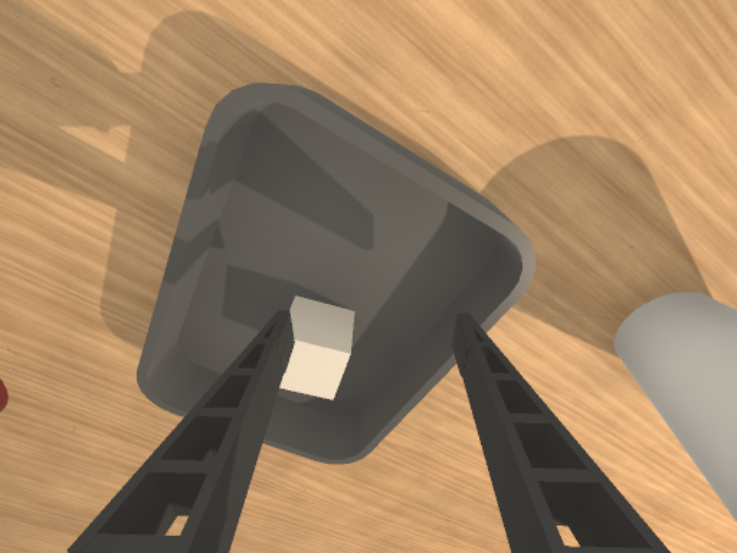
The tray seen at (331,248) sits 0.163 m from the camera.
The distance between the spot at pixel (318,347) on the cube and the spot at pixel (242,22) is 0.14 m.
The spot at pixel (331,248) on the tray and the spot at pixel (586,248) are 0.135 m apart.
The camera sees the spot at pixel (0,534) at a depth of 0.351 m.
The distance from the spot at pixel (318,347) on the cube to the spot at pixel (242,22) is 0.14 m.
